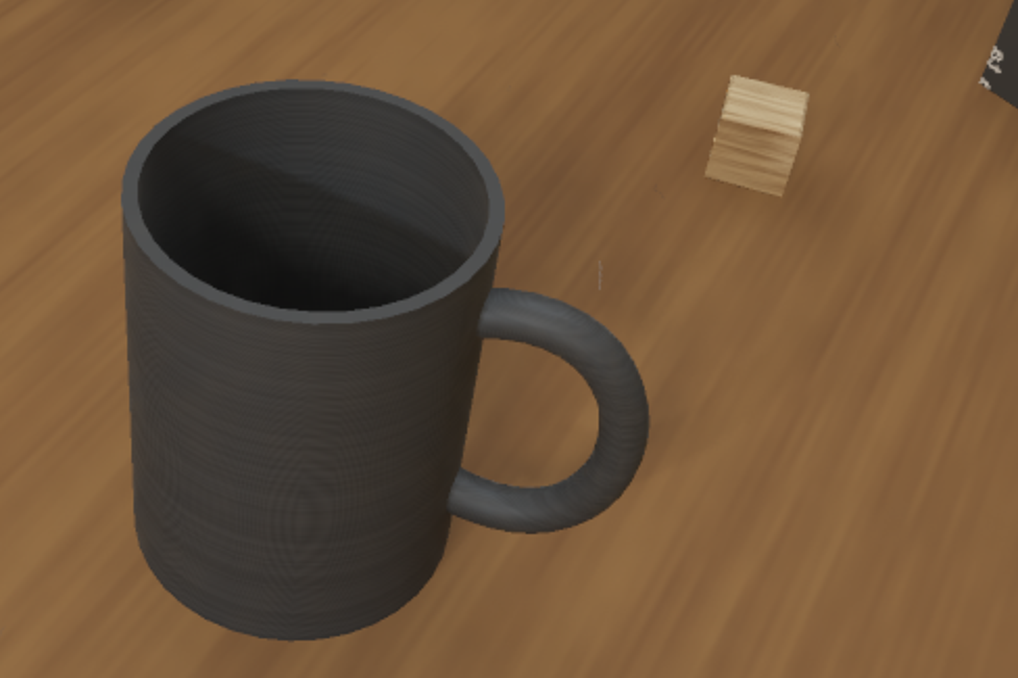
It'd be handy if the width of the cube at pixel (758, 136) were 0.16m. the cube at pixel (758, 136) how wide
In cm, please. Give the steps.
Depth ≈ 45.0 cm
Edges: (719, 126), (798, 146)
Size in pixels = √((798 - 719)² + (146 - 126)²) = 81 px
Focal length ≈ 1550 px
Physical size = depth · size in pixels / focal length = 45.0 · 81 / 1550 = 2.4 cm
